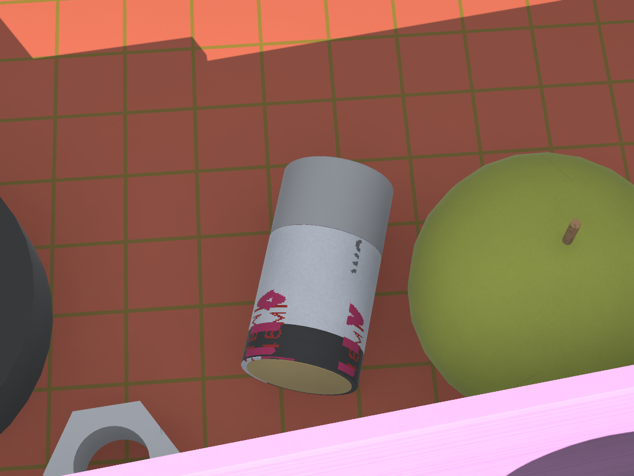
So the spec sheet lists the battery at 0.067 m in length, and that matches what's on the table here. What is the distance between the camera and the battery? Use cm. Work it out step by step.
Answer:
Physical size = 6.7 cm (given)
Opposite edges: (296, 390), (342, 159)
Size in the image = √((342 − 296)² + (390 − 159)²) = 236 px
Focal length ≈ 1150 px
Distance from the camera = focal length × physical size ÷ size in the image = 1150 × 6.7 ÷ 236 = 32.6 cm
